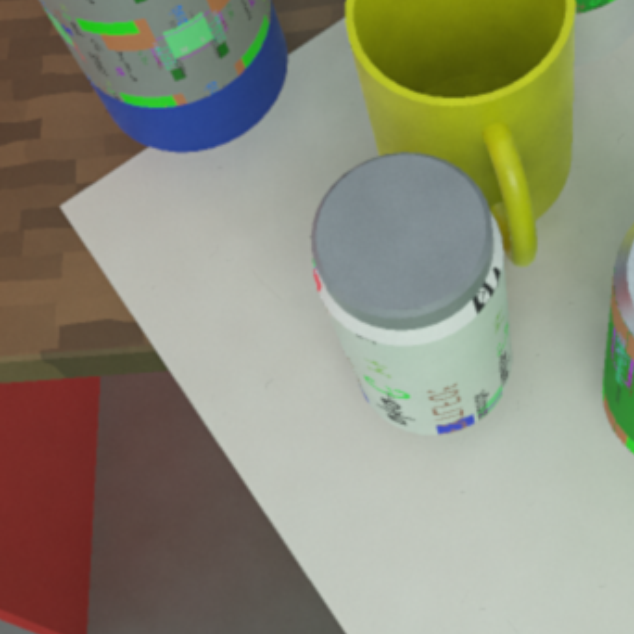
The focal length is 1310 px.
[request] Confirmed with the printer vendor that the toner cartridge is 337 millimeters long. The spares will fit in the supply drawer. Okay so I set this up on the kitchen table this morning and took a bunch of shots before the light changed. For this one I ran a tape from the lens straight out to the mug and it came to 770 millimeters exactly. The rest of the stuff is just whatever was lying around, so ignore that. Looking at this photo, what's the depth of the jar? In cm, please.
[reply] 56.7 centimetres
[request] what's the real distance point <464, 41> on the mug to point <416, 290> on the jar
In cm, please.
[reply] 25.3 centimetres
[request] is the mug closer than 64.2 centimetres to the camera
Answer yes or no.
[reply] No
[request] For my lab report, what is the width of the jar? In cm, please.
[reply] 8.2 centimetres
